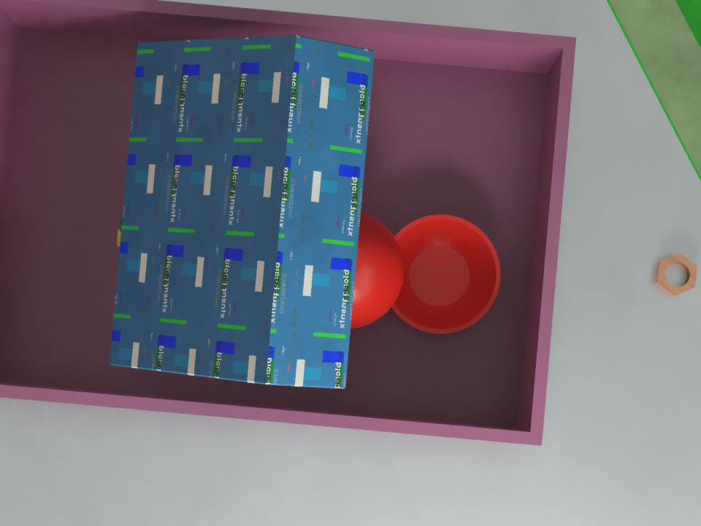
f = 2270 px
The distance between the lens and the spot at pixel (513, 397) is 1.55 metres.
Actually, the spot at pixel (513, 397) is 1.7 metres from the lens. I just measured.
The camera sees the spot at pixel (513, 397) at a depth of 1.7 metres.
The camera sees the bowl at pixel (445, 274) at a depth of 1.7 metres.
